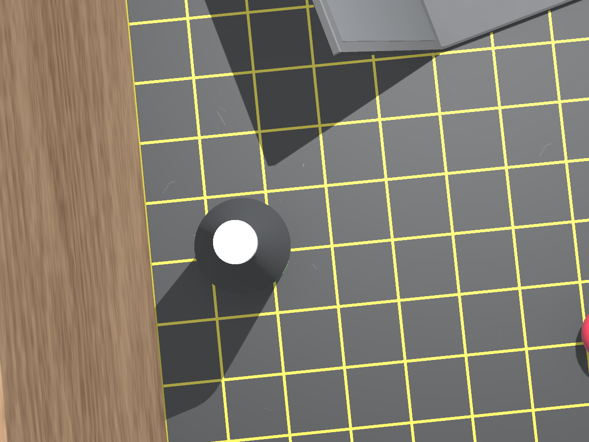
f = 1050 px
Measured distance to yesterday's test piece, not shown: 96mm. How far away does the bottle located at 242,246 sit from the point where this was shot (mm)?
710mm.
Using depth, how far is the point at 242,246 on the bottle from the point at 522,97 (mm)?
425mm.
